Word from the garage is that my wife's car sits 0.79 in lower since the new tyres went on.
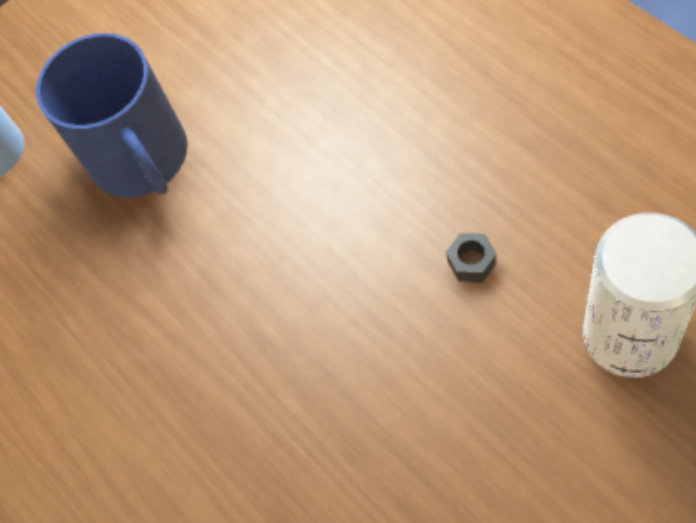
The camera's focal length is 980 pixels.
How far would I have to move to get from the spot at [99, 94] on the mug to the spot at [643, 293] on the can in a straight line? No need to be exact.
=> Approx. 19 in
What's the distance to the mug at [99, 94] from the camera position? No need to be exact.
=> Approx. 32 in
